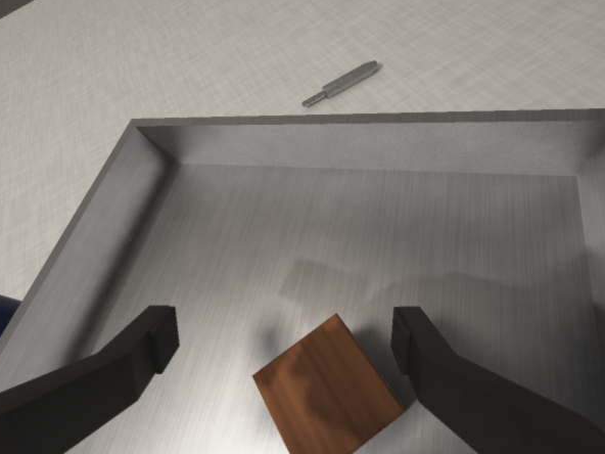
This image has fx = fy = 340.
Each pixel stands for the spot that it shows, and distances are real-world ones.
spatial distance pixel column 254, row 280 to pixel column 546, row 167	15.7 cm
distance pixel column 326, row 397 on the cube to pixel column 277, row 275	7.8 cm
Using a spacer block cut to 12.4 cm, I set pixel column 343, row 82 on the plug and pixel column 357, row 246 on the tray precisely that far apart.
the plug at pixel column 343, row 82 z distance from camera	23.1 cm
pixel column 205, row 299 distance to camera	18.5 cm
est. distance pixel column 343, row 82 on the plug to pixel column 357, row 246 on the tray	12.4 cm
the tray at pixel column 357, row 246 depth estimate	17.5 cm
